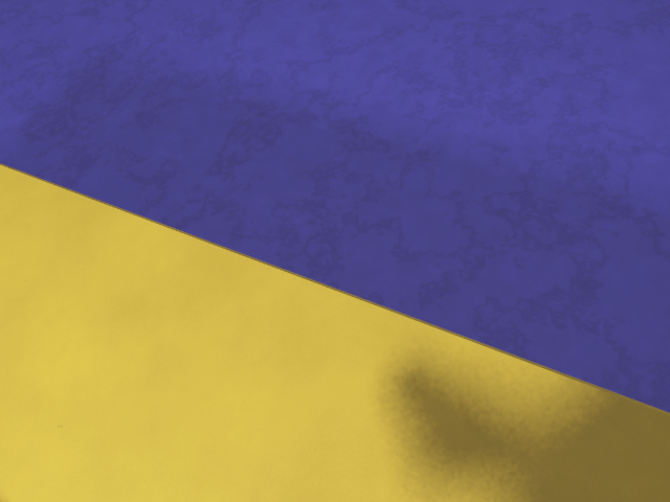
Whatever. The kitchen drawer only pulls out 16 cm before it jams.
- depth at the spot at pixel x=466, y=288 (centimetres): 116.9
